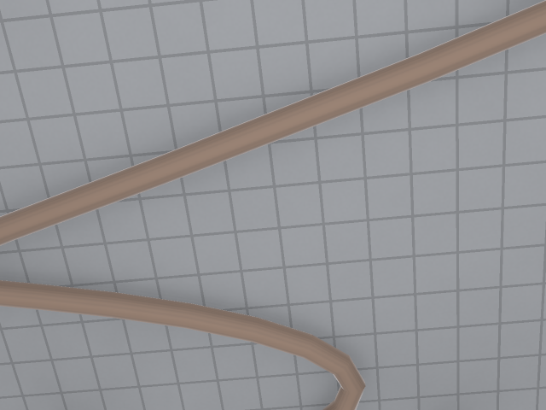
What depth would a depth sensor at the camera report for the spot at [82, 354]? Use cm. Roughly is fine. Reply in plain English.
The distance from the camera to the spot at [82, 354] is 15 cm.
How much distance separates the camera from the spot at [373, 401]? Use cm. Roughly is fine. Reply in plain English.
The spot at [373, 401] has a depth from the camera of 15 cm.
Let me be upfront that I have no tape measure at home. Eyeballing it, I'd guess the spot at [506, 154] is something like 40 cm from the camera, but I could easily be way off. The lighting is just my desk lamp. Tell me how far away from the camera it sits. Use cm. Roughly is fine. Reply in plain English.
The depth at the spot at [506, 154] is 13 cm.
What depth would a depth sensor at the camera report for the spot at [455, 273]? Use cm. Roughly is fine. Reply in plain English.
The camera is separated from the spot at [455, 273] by 14 cm.
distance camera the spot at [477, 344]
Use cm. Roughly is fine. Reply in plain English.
Along the camera's viewing axis, the spot at [477, 344] is 15 cm out.
